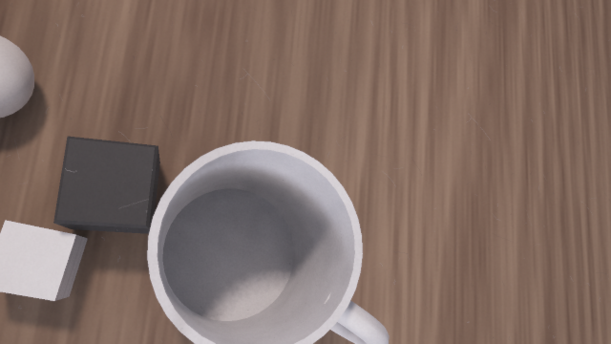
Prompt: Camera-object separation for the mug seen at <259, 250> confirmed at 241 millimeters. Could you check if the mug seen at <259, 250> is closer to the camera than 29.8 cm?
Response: yes

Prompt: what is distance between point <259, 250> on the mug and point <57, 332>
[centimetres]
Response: around 10.2 cm

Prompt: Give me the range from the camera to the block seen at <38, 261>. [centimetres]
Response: around 19 cm

